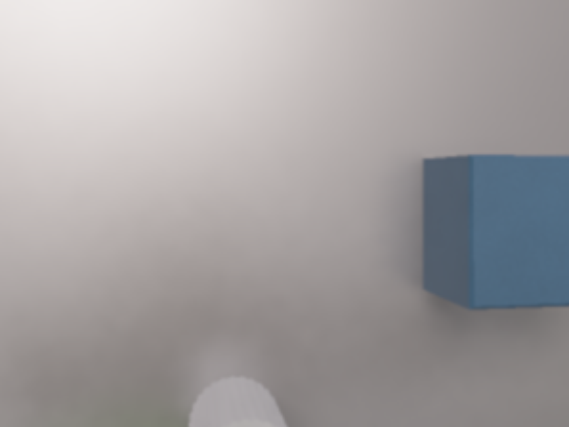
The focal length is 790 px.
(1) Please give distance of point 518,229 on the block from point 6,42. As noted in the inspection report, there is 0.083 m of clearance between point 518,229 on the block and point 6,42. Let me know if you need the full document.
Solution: 0.083 m
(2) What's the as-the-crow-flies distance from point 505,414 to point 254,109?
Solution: around 0.068 m
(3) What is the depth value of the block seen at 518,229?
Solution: around 0.113 m
